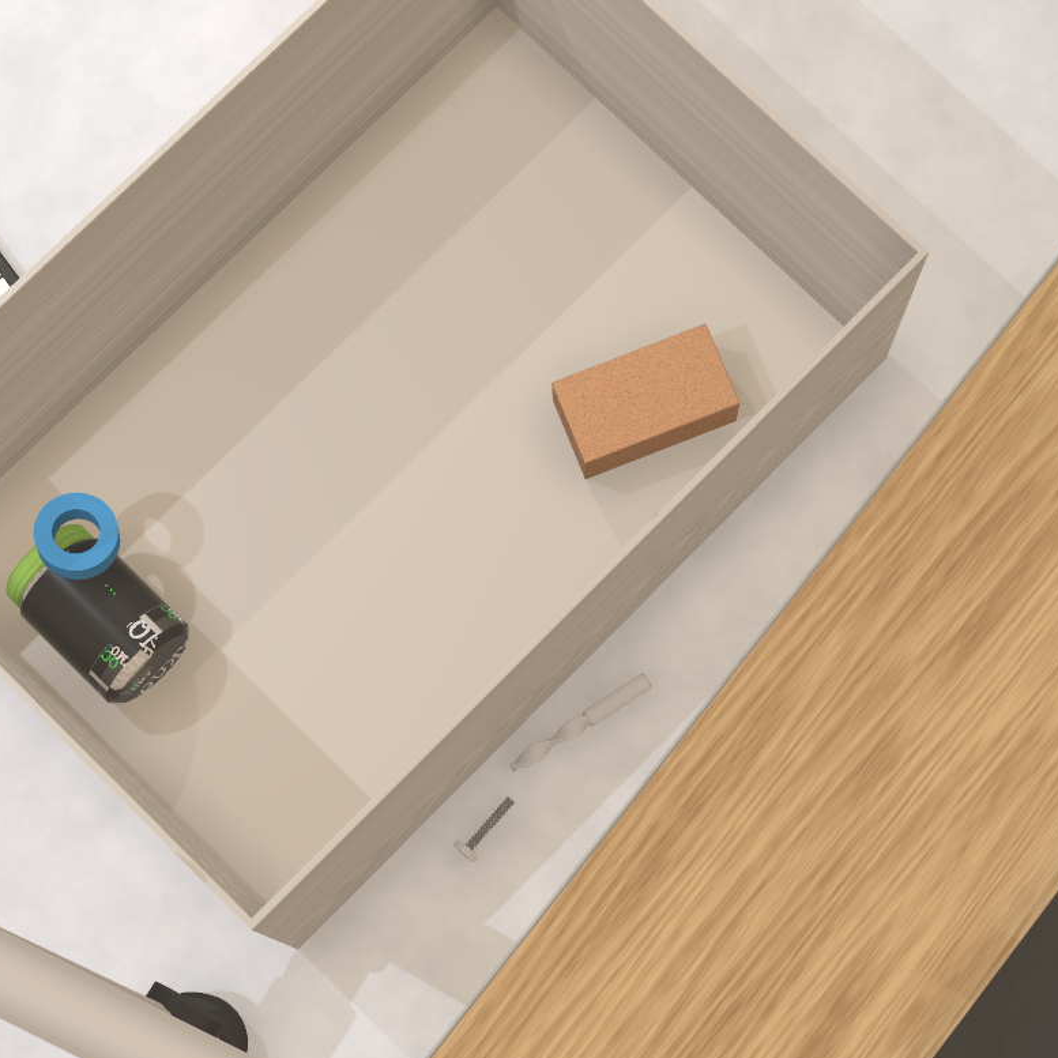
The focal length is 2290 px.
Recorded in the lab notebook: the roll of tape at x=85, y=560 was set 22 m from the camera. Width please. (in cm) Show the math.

22 m can't be right, so I'll go by the picture.
Distance ≈ 155.2 cm
Edges: (34, 536), (119, 536)
Size in the image = 119 − 34 = 85 px
Physical size = distance × size in the image / focal length = 155.2 × 85 / 2290 = 5.8 cm
